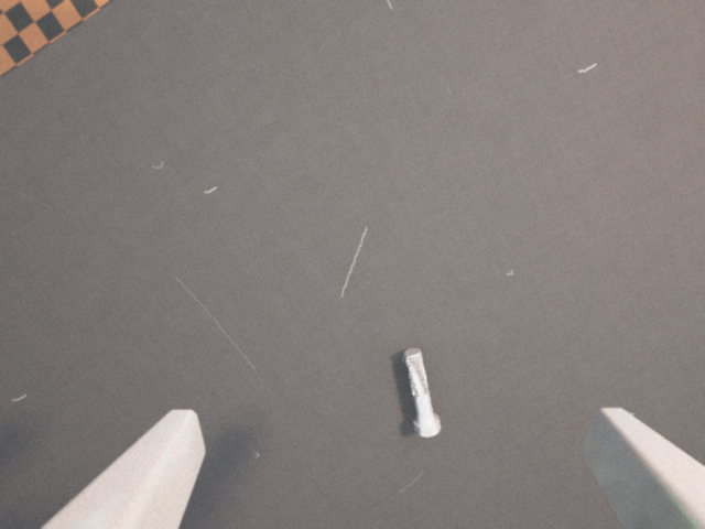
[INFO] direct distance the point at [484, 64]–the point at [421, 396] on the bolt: 0.183 m
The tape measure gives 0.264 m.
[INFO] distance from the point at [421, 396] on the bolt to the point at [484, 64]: 0.264 m
